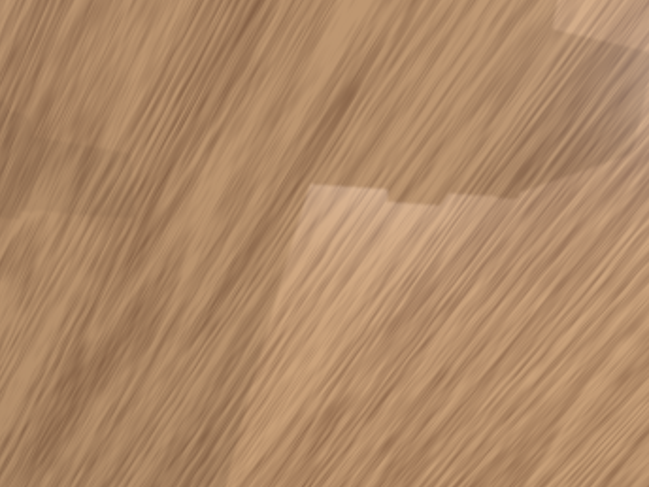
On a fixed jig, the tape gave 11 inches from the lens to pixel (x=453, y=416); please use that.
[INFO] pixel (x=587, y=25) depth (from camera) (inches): 9.1
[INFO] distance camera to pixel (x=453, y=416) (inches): 11
